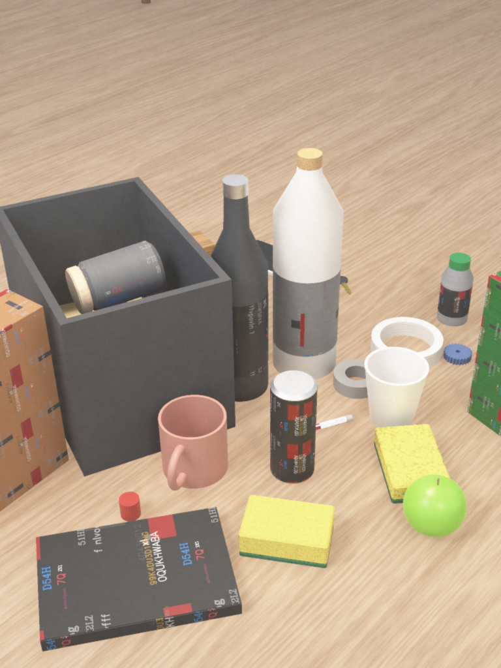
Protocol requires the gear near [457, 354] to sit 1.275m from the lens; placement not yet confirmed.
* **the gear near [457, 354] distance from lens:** 1.28m
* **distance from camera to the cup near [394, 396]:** 1.122m
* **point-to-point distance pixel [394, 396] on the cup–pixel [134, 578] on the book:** 0.381m
